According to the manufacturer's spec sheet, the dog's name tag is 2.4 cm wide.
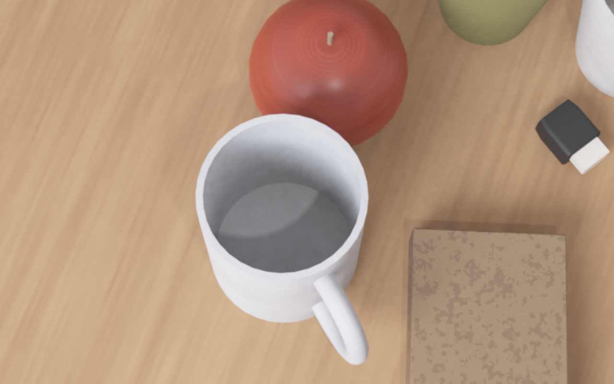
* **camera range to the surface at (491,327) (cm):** 61
